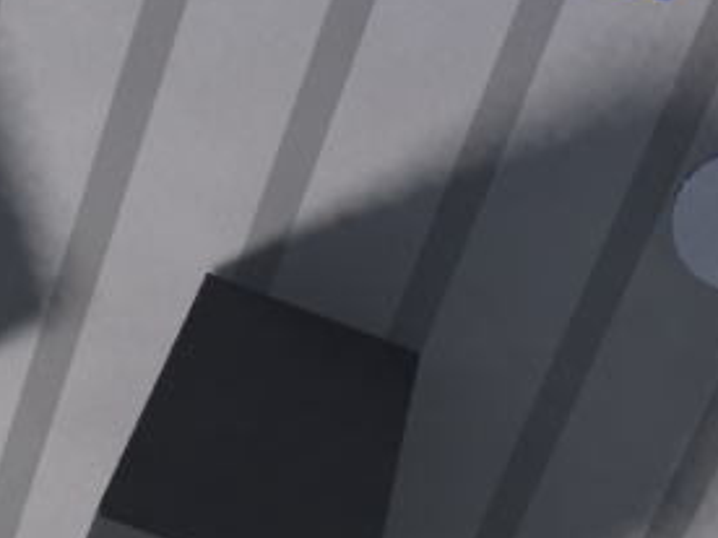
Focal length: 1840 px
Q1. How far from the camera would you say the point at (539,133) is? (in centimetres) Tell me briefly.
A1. Close to 27.3cm.

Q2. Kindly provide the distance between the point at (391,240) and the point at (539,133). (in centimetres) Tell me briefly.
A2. 2.9cm or so.

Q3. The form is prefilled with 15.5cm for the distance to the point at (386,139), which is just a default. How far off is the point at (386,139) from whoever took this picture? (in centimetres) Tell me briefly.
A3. The depth is 27.7cm.

